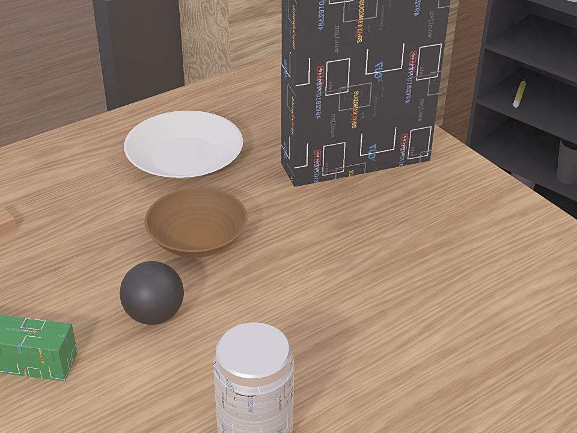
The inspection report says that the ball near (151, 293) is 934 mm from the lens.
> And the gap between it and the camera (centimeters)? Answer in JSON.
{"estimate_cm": 93.4}
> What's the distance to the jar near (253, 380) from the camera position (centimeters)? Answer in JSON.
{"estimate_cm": 78.2}
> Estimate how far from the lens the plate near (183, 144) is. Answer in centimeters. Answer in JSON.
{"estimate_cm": 123.3}
